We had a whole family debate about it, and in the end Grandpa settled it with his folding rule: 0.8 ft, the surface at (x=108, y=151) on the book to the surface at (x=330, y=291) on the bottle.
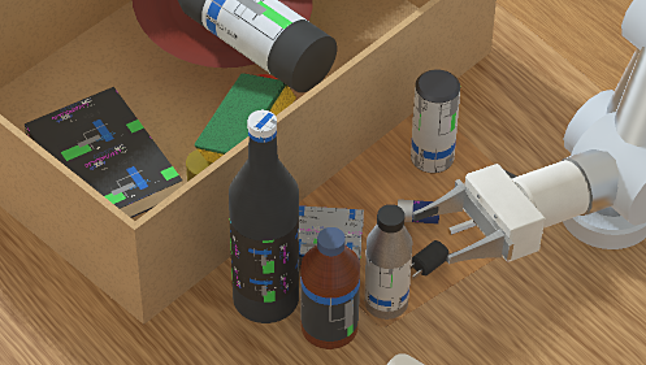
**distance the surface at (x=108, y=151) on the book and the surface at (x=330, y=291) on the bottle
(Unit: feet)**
0.8 ft.

